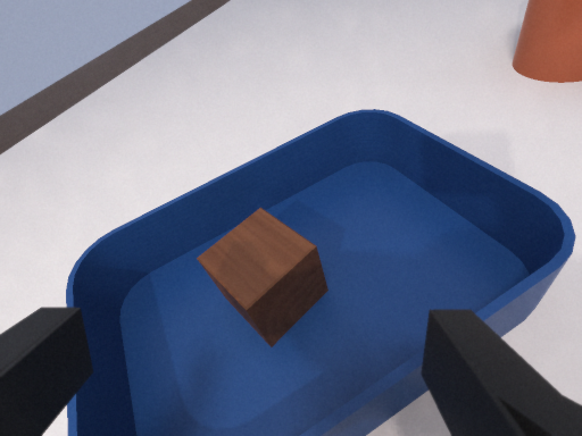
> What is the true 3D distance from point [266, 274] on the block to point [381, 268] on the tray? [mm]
~74mm
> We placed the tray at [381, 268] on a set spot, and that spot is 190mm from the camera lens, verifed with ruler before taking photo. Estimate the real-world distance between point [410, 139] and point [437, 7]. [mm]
~338mm
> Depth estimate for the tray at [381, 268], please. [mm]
190mm
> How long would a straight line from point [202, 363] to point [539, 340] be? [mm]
~163mm
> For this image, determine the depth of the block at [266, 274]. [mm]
~151mm
